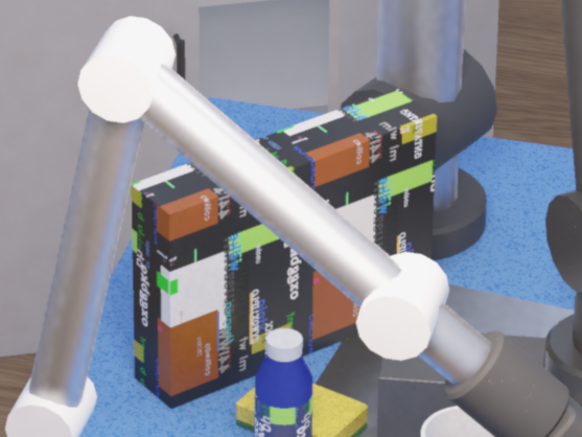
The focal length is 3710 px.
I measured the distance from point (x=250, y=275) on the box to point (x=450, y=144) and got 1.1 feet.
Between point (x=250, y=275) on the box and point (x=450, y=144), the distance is 1.1 feet.
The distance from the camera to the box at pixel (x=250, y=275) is 12.8 feet.
